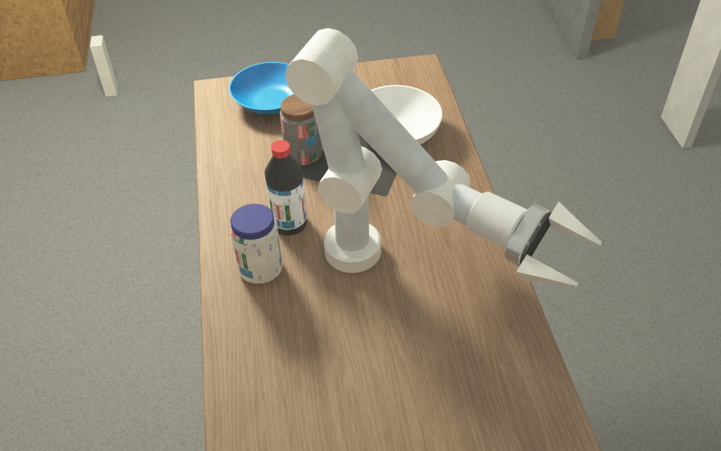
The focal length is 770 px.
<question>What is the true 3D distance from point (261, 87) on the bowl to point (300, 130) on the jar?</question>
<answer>11 in</answer>
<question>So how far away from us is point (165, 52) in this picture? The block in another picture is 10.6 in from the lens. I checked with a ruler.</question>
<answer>129.2 in</answer>
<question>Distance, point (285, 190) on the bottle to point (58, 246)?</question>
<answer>60.5 in</answer>
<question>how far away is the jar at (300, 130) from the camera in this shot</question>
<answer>55.1 in</answer>
